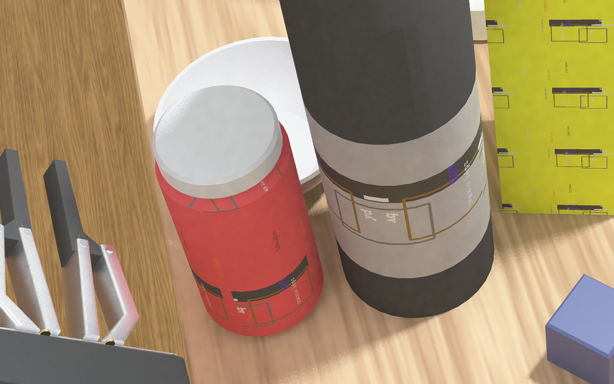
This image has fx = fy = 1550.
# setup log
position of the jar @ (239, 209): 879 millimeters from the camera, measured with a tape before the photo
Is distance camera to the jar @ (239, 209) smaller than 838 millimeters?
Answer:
no
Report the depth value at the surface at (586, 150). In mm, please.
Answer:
approx. 956 millimeters
